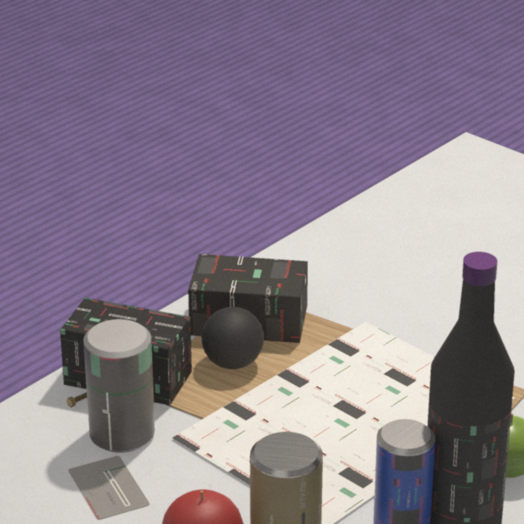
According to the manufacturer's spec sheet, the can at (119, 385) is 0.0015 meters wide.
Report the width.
It looks closer to 0.06 meters, so I'd double-check that 0.0015 meters.
